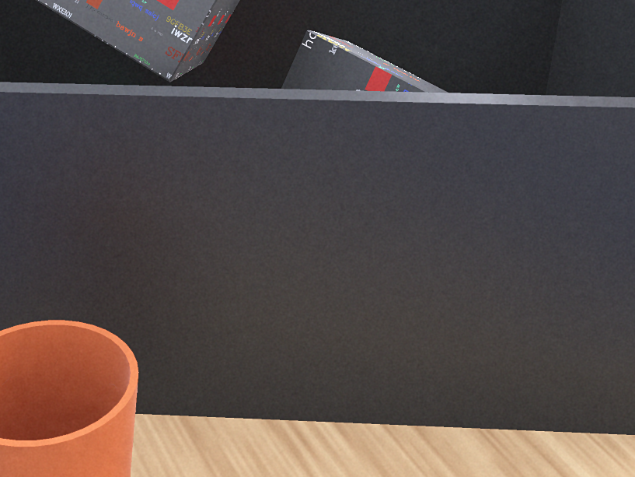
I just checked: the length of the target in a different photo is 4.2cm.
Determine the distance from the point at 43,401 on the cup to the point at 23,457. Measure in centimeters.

7cm.

